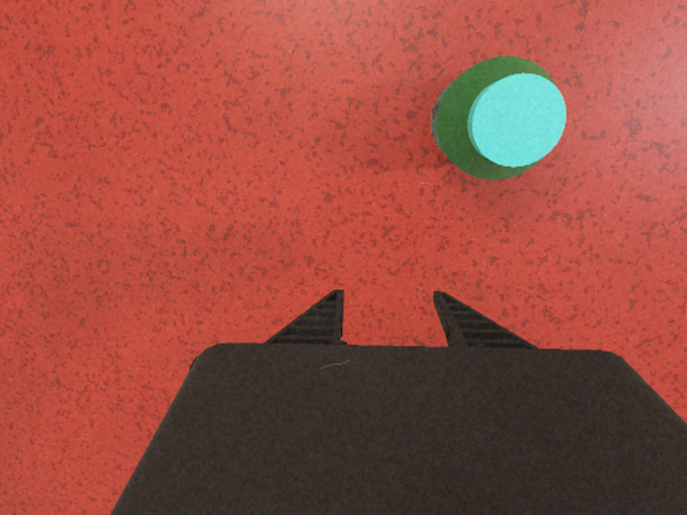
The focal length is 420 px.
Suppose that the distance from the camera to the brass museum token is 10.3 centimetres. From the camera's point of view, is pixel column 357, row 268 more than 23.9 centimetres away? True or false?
True
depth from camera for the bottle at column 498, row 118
14.2 centimetres
